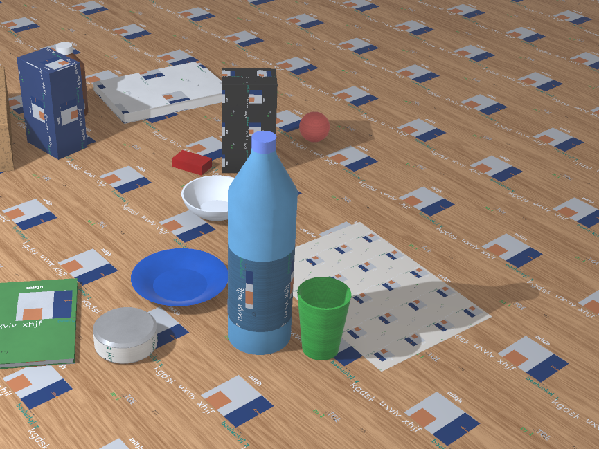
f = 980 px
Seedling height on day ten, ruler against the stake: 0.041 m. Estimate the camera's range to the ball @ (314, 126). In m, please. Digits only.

1.8

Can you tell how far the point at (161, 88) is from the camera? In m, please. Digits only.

1.95

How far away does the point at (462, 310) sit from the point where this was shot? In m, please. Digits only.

1.42

